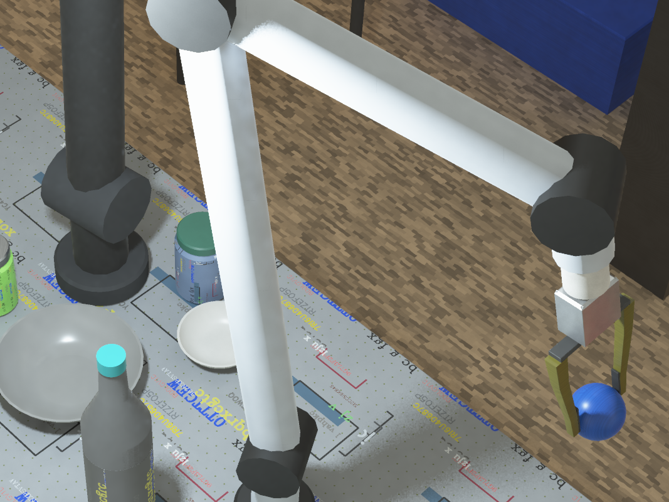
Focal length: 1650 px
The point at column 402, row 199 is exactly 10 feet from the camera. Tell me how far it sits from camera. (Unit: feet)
10 feet.
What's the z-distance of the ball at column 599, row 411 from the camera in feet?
5 feet from the camera.
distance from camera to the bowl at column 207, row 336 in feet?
Depth: 6 feet.
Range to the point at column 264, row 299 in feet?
The depth is 5 feet.
